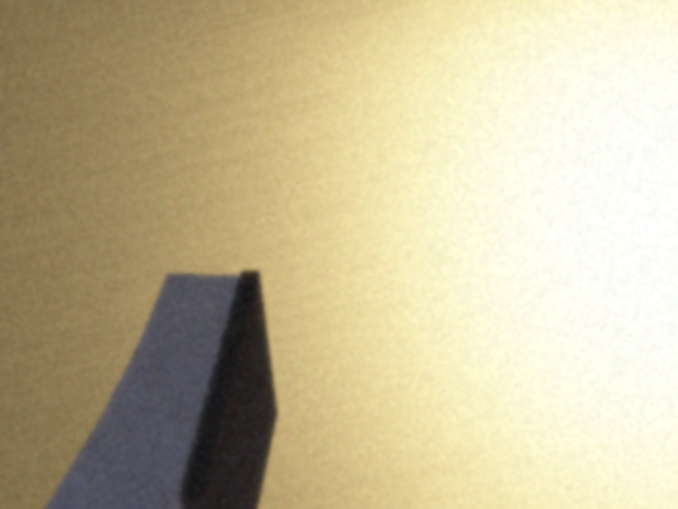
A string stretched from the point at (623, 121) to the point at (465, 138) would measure 0.018 m.
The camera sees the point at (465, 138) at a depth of 0.156 m.
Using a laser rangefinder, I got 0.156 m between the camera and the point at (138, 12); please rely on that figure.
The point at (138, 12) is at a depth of 0.156 m.
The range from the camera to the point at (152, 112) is 0.162 m.
